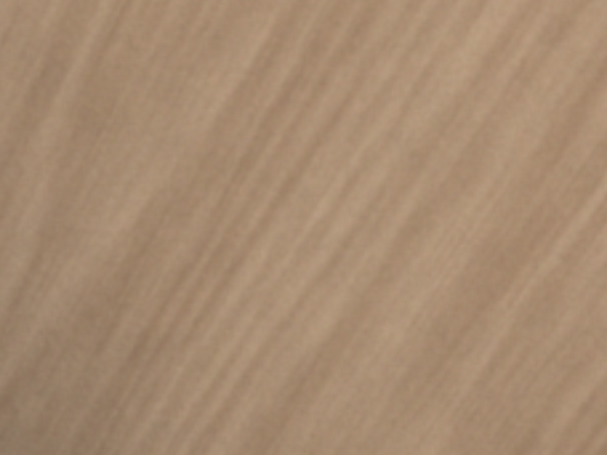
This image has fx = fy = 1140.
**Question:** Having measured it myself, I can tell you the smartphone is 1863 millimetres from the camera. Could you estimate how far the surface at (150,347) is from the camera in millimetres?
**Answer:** 160 millimetres

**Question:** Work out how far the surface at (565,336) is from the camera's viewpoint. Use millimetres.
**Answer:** 147 millimetres

